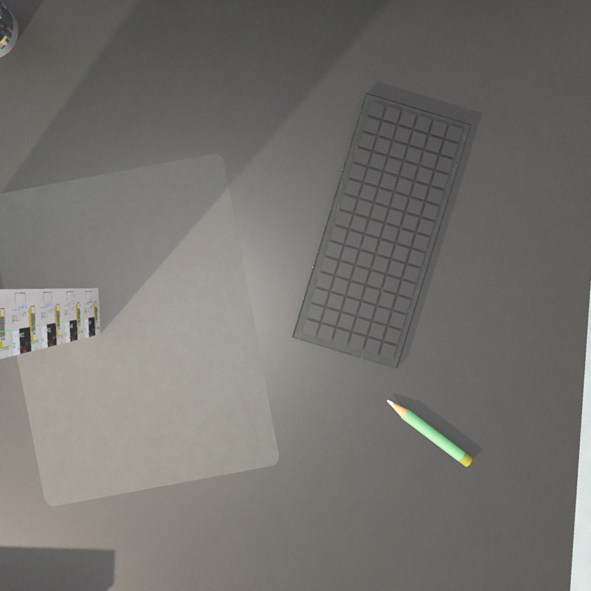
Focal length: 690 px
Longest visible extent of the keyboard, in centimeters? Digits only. 29.9
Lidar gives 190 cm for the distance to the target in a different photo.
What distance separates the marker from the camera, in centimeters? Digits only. 82
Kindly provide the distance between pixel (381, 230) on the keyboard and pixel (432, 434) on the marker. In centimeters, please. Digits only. 24.8
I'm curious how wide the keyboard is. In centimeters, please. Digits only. 12.9
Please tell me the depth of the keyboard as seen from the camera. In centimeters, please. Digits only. 81.5
